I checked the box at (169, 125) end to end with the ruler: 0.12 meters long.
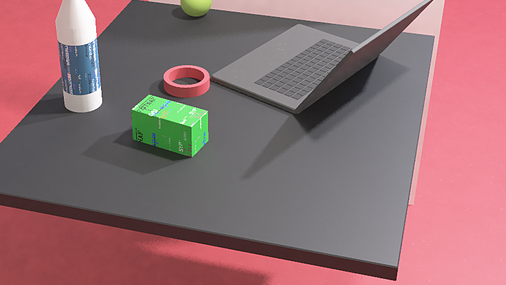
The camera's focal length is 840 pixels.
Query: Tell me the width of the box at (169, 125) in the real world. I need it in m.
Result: about 0.07 meters
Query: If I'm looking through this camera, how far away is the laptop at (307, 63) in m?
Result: about 1.49 meters
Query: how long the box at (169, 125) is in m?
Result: 0.12 meters
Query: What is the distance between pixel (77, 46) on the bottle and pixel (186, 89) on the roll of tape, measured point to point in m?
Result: about 0.2 meters
